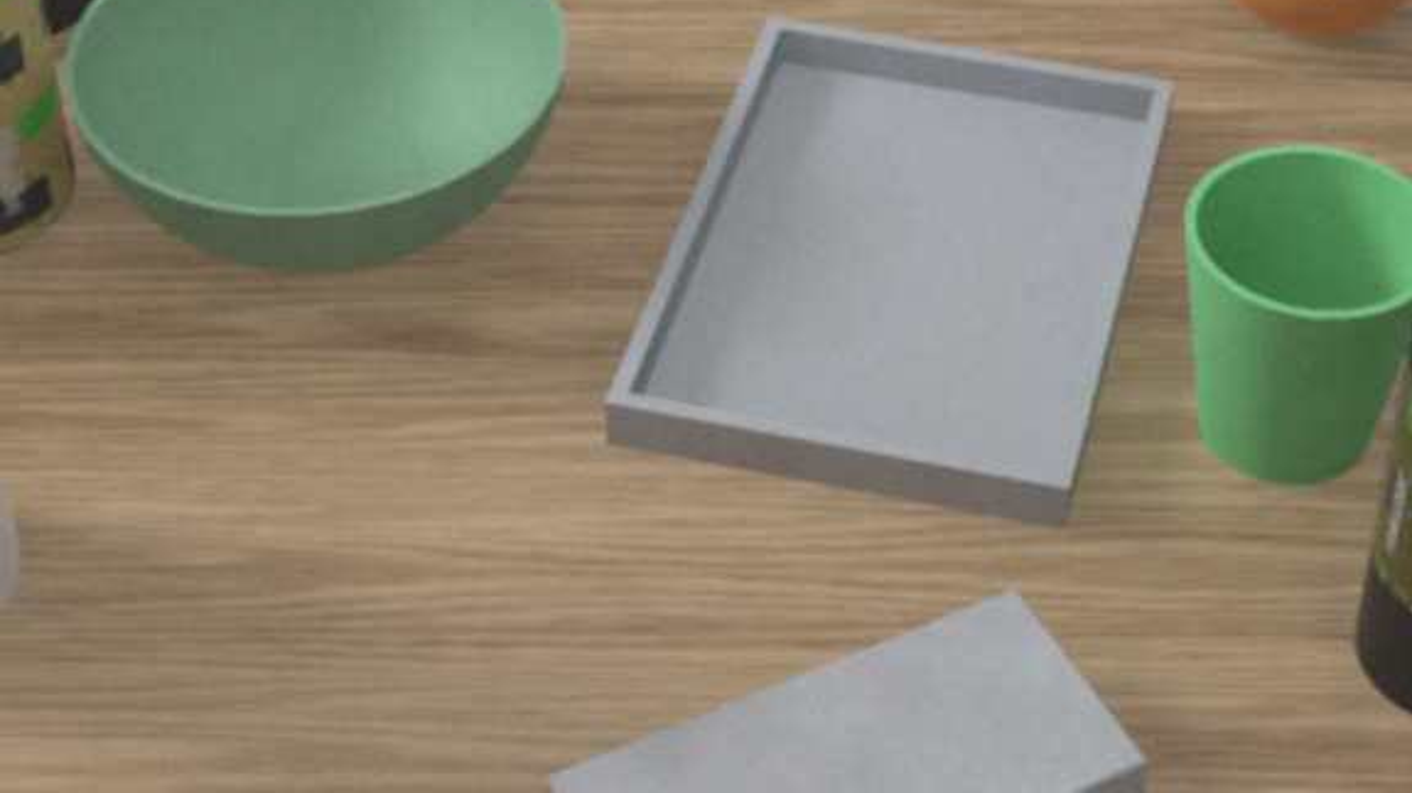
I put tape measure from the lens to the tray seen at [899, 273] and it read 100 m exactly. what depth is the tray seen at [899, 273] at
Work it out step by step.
100 m can't be right, so I'll go by the picture.
Actual size: about 14.5 cm
Edges: (681, 223), (1121, 306)
Apparent size = sqrt((1121 - 681)^2 + (306 - 223)^2) = 448 px
Focal length: about 3120 px
Depth = focal length * actual size / apparent size = 3120 * 14.5 / 448 = 101.0 cm
